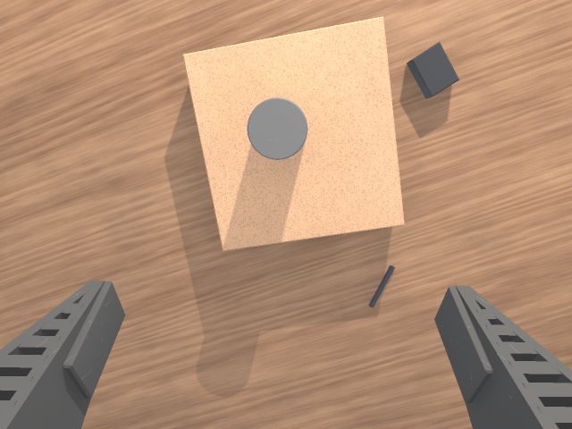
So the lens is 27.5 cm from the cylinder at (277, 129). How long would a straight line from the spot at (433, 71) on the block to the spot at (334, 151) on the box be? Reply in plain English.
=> I get 11.4 cm.
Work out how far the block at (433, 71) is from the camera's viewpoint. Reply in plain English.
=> The camera is 33.1 cm from the block at (433, 71).
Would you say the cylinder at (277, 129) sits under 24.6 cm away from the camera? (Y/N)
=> N
